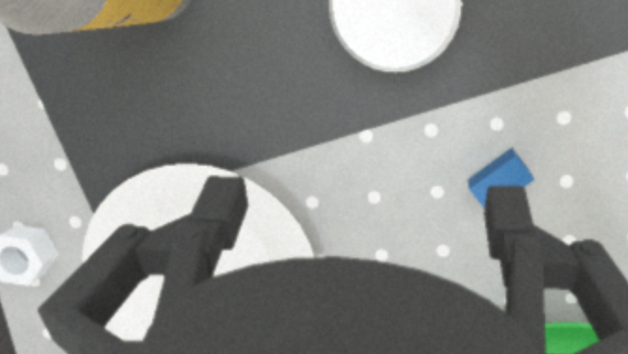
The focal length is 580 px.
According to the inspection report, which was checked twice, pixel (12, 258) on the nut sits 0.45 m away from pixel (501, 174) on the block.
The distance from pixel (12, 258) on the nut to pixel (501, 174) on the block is 0.45 m.
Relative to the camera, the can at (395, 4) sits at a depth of 0.41 m.
